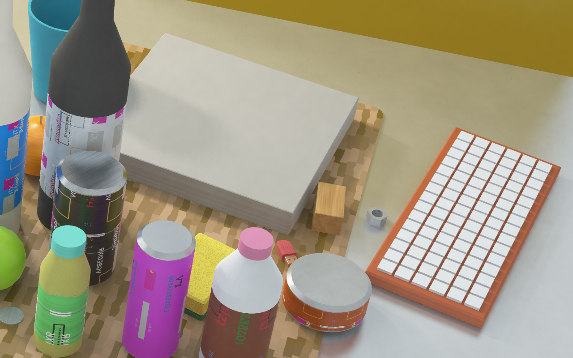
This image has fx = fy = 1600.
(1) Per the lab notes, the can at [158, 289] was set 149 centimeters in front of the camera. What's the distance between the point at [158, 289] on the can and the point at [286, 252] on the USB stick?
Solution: 24 centimeters
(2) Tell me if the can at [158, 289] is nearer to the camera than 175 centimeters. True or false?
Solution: true
